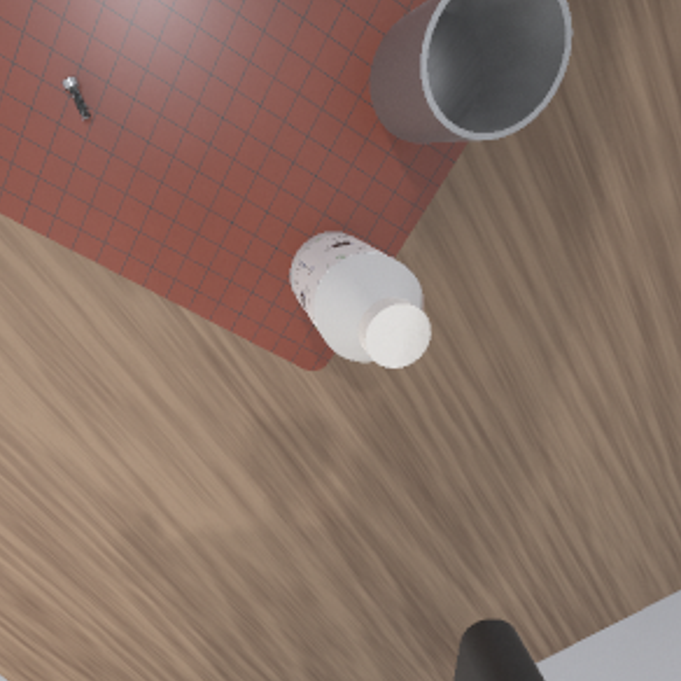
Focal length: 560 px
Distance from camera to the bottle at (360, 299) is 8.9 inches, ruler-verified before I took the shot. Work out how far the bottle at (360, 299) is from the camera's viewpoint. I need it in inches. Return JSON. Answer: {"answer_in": 8.9}
